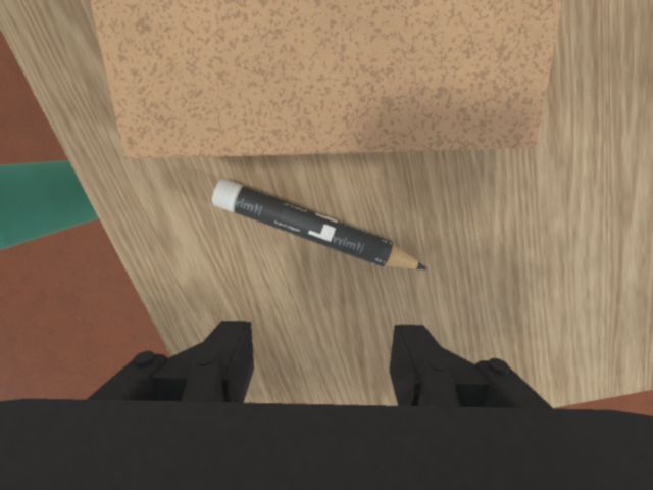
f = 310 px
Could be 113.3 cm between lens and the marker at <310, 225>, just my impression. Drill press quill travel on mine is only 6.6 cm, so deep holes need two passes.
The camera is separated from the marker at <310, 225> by 18.2 cm.
